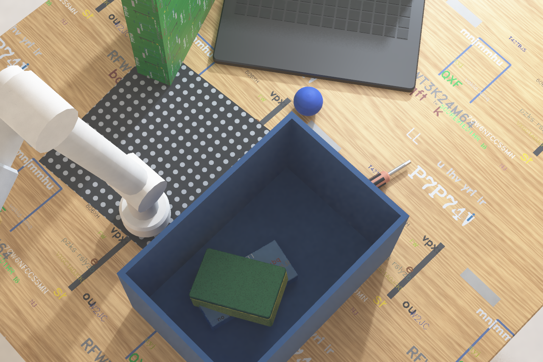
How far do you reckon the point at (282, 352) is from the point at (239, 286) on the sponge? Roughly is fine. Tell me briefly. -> About 5 inches, straight-line.
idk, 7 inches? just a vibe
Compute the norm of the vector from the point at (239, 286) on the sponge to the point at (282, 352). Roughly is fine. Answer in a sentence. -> It's about 5 inches.
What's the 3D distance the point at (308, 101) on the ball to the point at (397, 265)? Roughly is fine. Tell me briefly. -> Approximately 10 inches.
